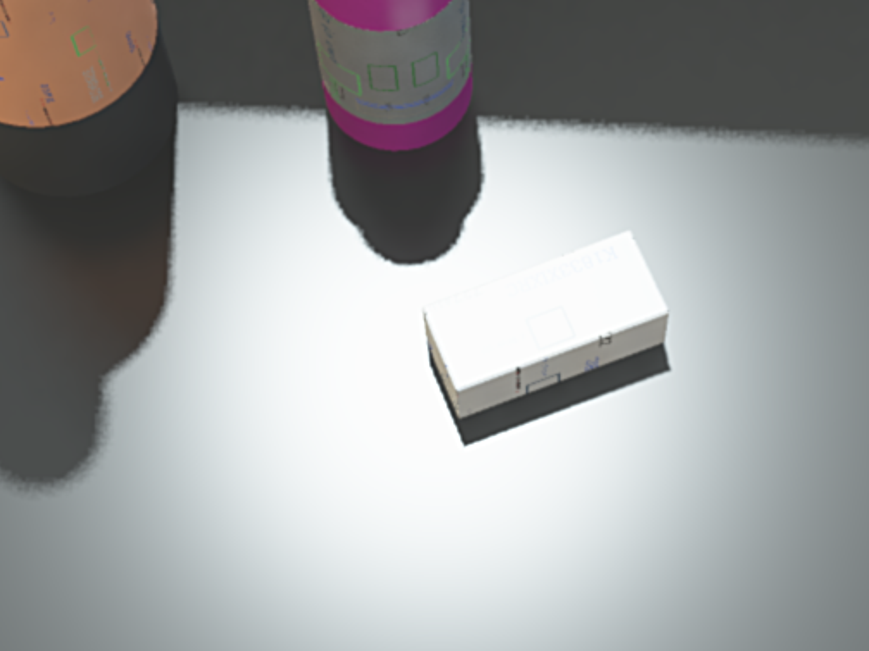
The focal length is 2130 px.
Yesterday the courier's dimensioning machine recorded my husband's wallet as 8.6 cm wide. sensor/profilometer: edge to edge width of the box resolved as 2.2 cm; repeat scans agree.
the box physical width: 2.2 cm
